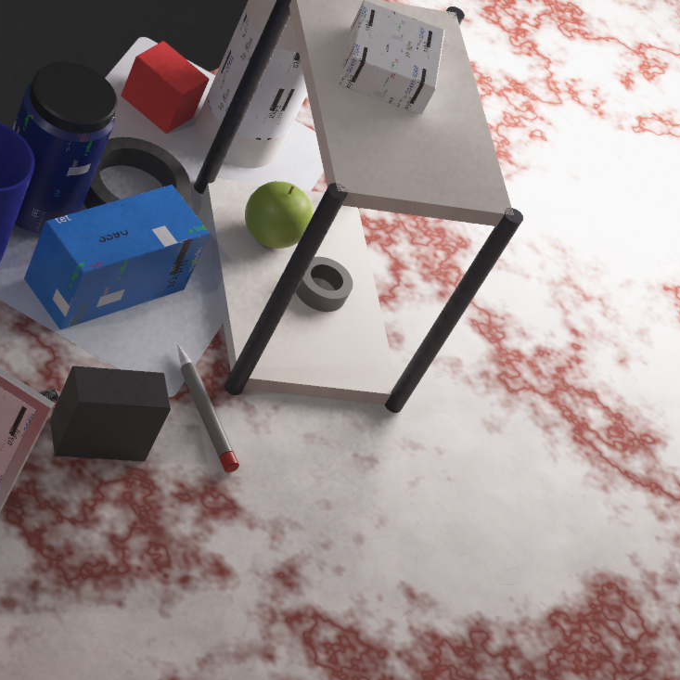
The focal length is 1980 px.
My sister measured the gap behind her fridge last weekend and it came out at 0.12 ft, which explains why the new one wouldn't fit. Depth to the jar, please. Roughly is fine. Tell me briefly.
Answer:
Measured from the camera, the jar is 6 ft away.
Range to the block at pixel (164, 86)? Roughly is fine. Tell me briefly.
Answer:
Seen from the camera, the block at pixel (164, 86) lies at a depth of 6 ft.
